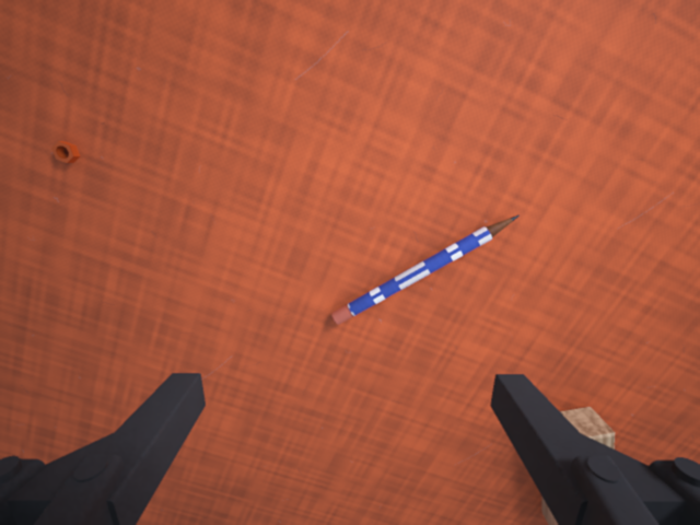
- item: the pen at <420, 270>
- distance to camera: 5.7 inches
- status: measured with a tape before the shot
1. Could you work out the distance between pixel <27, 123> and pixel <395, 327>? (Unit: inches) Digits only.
7
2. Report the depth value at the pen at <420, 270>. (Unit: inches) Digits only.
5.7
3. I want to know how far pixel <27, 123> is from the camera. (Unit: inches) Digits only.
5.1
